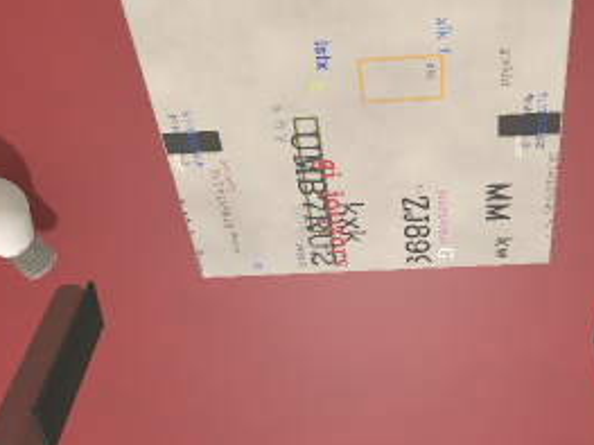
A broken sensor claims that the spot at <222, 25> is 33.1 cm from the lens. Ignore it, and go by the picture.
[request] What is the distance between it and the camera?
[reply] 25.5 cm or so.
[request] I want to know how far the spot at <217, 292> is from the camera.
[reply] Its depth is about 40.4 cm.
